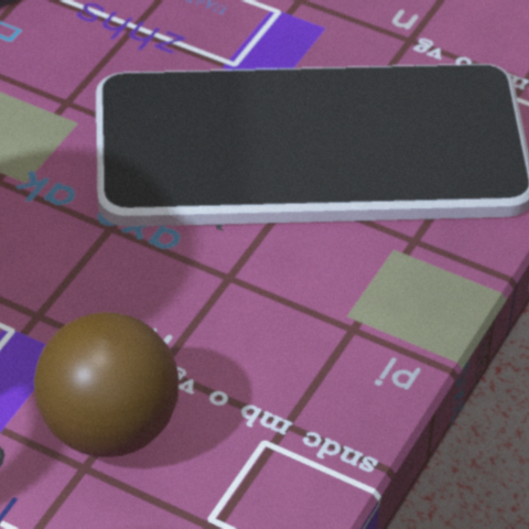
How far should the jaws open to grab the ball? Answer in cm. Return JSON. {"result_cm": 4.2}
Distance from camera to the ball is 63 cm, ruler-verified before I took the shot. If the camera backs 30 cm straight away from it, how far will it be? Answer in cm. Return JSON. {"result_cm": 93}
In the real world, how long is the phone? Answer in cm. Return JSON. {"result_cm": 14.3}
